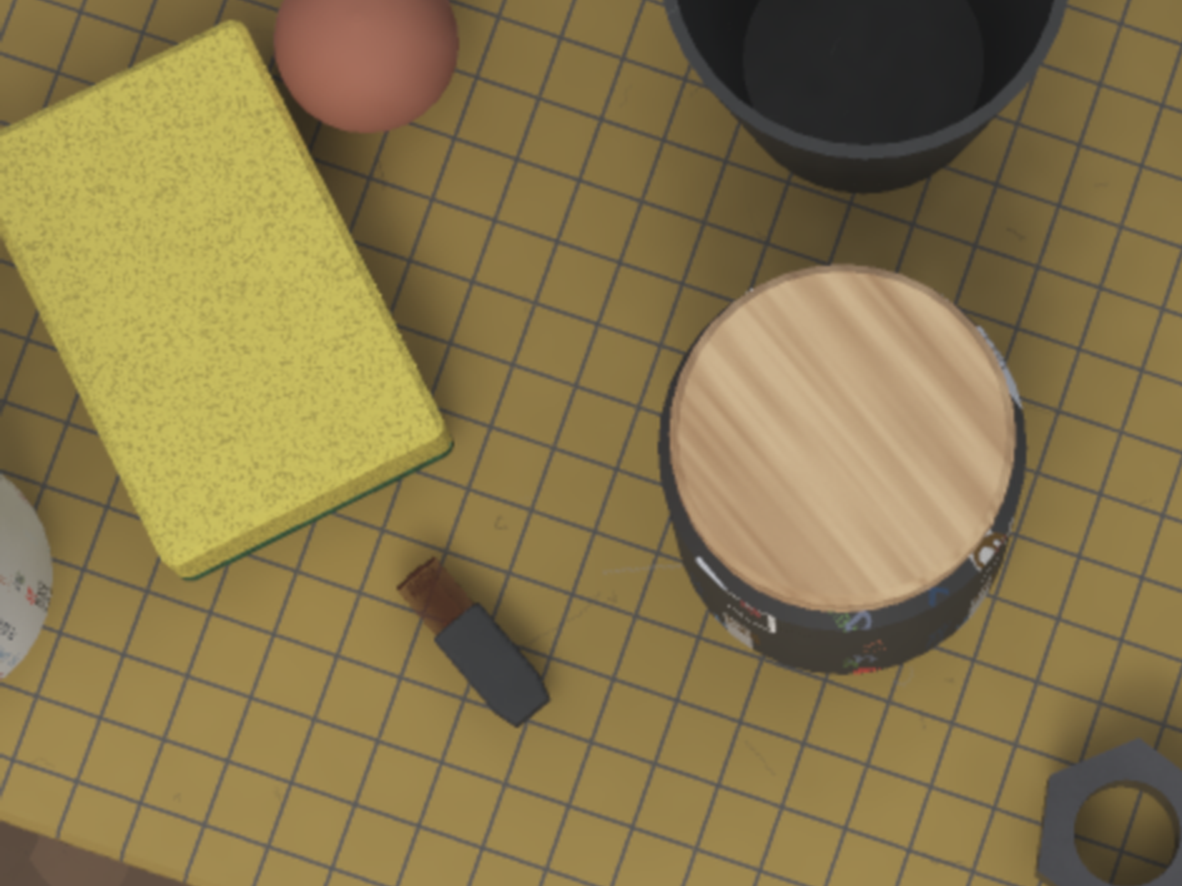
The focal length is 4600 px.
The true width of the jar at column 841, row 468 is 7.8 cm.
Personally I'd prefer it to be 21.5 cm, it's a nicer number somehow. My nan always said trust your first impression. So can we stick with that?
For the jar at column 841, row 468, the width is 7.8 cm.
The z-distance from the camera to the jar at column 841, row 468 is 97.2 cm.
